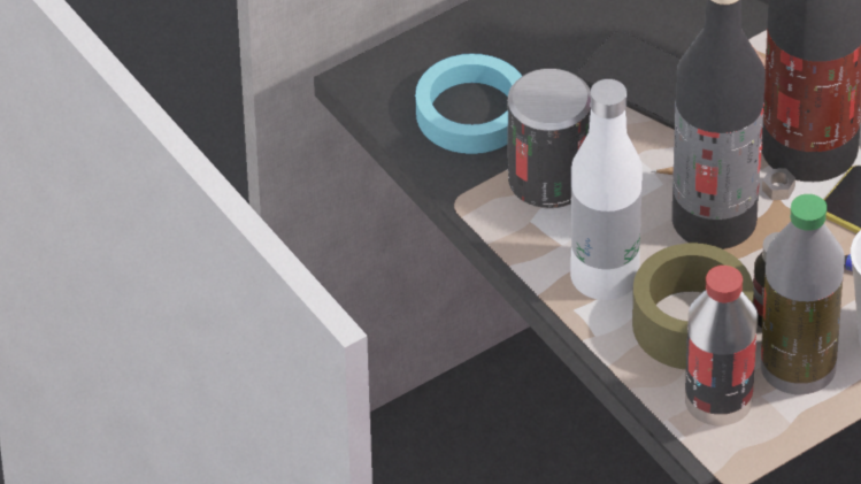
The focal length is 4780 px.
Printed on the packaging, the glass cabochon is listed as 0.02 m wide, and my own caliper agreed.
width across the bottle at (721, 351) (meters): 0.06
